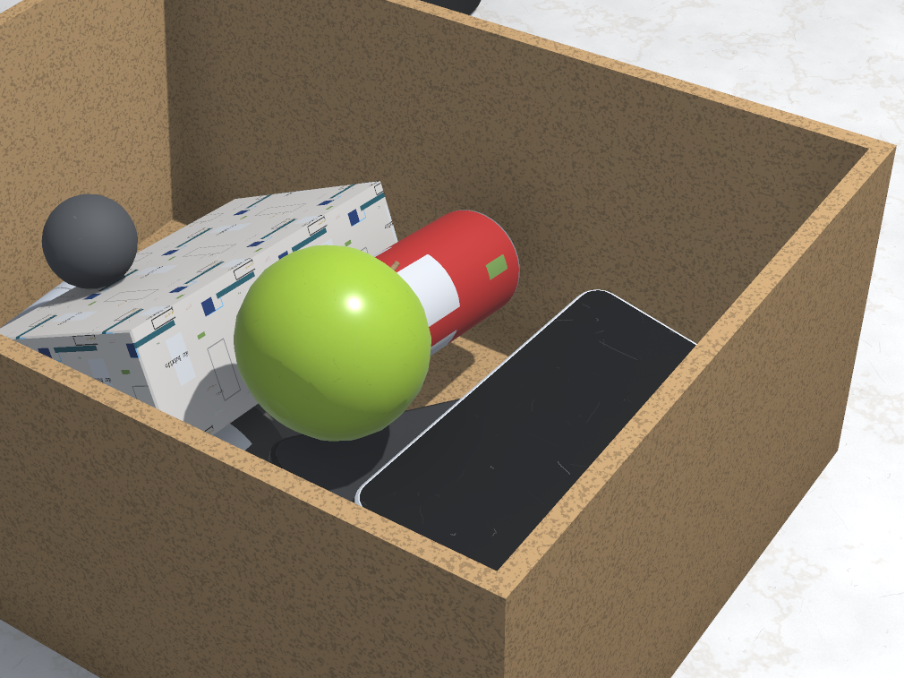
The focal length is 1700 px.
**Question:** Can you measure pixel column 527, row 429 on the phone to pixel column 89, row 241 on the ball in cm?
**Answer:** Around 21.1 cm.

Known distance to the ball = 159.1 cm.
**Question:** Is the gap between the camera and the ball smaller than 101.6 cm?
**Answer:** Nope.

